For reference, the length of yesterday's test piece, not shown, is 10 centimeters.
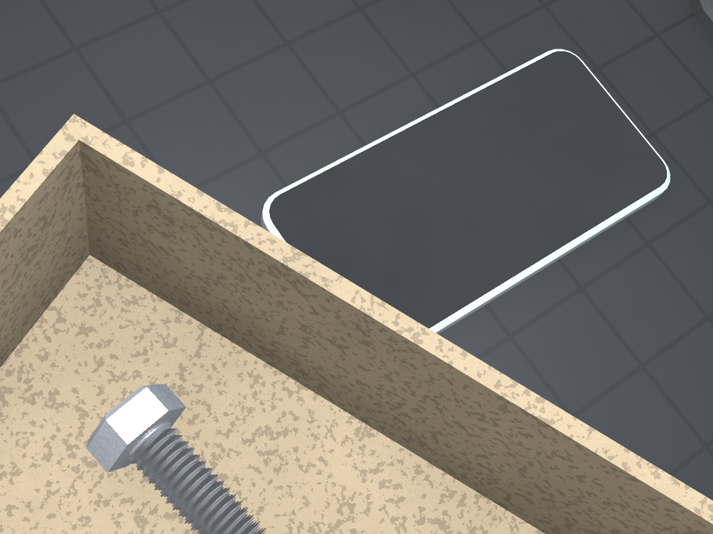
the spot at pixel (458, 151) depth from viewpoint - 38 centimeters
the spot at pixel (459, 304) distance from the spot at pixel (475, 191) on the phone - 4 centimeters
